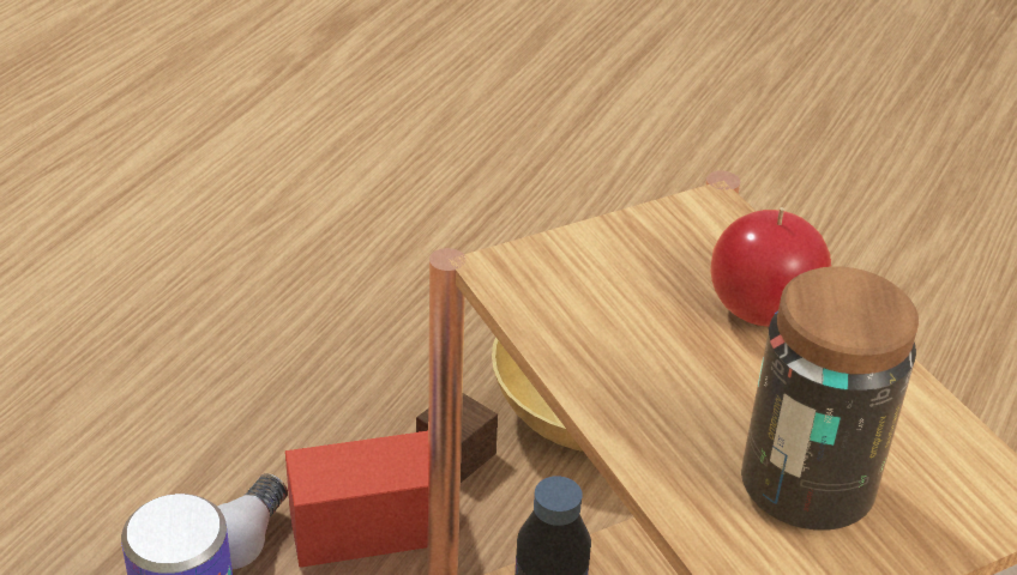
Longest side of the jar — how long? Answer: 12.6 cm
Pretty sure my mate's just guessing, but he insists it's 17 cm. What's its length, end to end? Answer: 12.6 cm
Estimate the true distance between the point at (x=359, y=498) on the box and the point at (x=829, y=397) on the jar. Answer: 47.6 cm
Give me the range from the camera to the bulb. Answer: 105.5 cm
